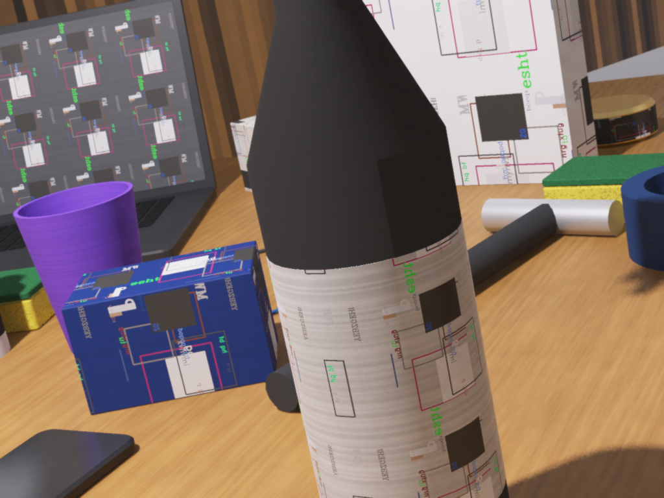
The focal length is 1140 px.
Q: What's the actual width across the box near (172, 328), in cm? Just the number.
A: 13
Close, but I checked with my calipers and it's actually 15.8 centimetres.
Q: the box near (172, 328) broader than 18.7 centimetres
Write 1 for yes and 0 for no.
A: 0
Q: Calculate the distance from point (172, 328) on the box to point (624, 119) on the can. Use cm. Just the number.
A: 69.5
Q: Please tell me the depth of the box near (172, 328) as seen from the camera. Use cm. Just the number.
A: 85.7
